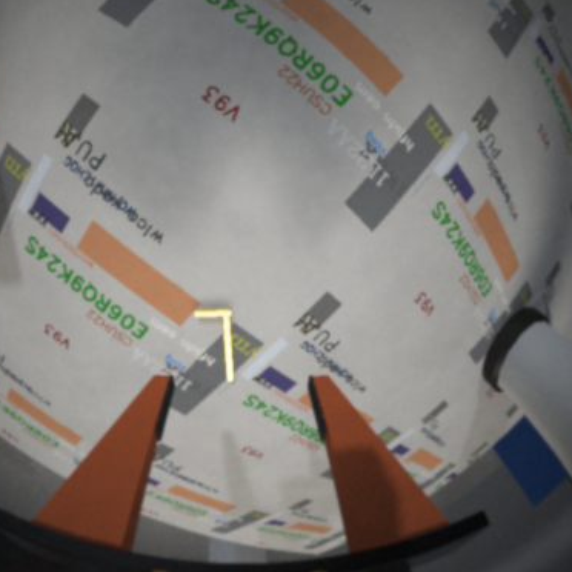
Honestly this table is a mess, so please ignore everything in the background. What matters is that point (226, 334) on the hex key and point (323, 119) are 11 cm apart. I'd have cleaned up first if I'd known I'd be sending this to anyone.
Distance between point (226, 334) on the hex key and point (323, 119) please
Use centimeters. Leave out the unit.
11

